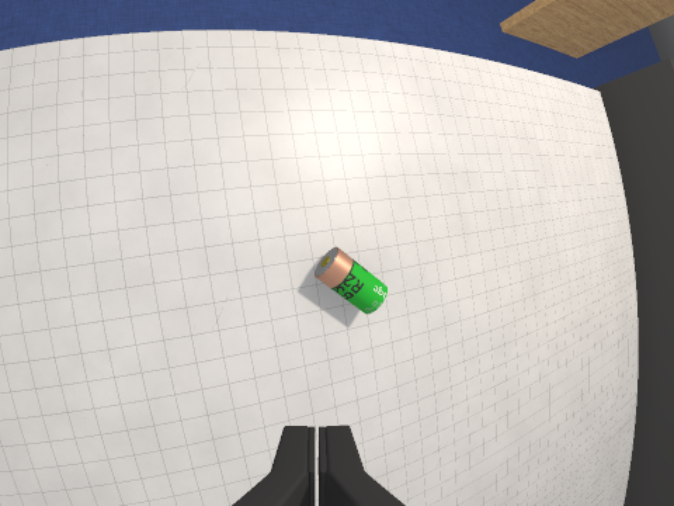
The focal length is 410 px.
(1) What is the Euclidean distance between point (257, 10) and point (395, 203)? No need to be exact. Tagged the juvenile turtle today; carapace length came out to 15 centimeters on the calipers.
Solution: The direct distance between point (257, 10) and point (395, 203) works out to 109 centimeters.
